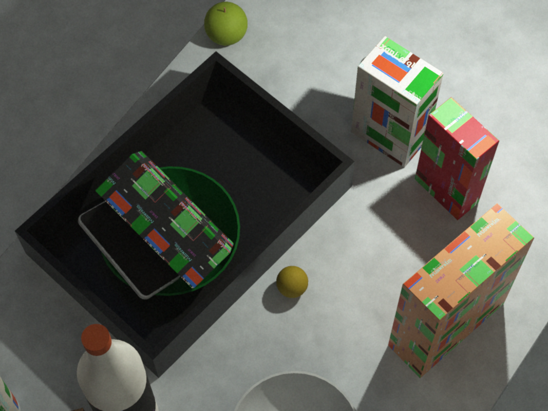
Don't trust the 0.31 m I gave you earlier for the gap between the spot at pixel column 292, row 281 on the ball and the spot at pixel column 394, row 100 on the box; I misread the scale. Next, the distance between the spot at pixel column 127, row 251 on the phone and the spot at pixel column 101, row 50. about 1.38 m
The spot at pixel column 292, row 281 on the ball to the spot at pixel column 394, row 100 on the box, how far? about 0.27 m
